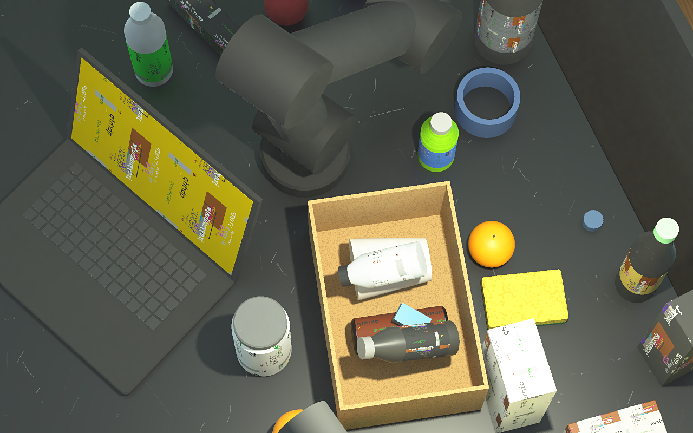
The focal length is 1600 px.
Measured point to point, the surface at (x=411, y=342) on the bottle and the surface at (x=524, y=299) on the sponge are 22 centimetres apart.
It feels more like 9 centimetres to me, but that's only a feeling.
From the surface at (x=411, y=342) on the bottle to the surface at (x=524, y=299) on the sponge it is 22 centimetres.
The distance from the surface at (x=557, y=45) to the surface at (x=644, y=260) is 75 centimetres.
